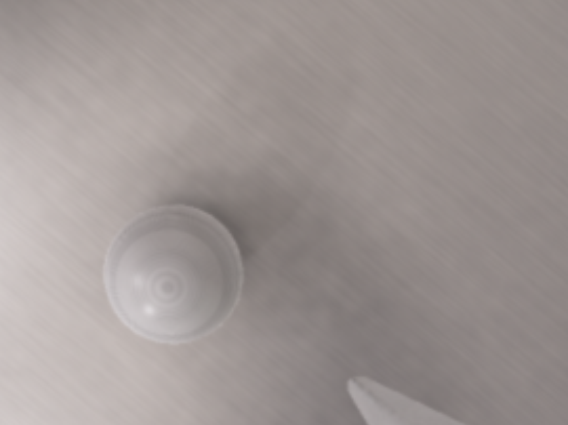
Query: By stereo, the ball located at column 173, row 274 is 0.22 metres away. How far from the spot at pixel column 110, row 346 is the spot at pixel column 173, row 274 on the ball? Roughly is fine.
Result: It comes to 0.08 metres.
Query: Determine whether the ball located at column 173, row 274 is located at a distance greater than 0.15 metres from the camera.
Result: yep
